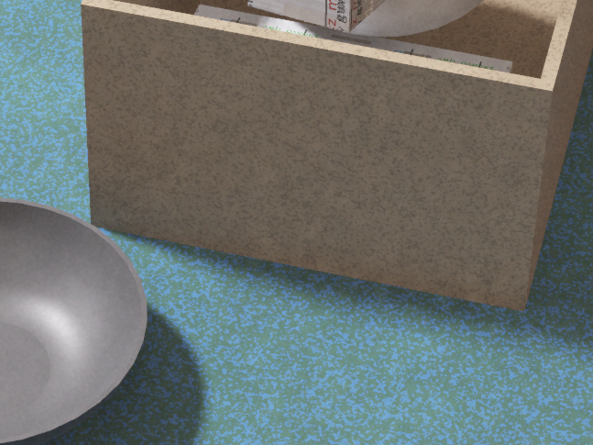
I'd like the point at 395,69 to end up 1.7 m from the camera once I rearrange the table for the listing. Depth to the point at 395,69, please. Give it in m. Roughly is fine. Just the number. 1.4
